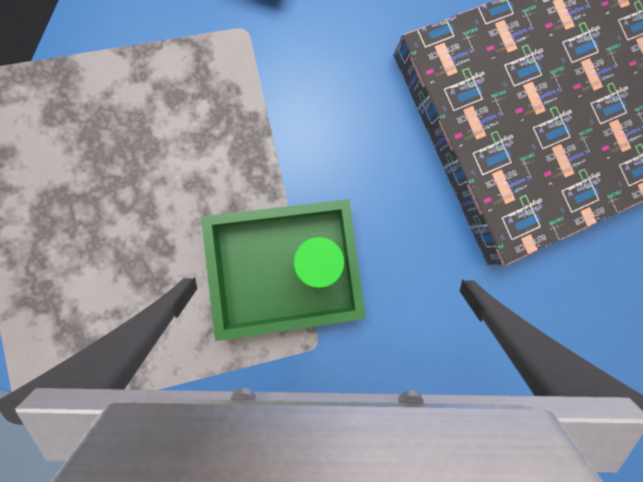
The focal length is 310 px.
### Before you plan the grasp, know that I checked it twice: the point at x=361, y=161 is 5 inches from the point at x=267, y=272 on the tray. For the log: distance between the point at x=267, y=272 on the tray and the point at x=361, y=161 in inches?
5 inches

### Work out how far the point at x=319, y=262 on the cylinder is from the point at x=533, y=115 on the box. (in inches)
8.8 inches

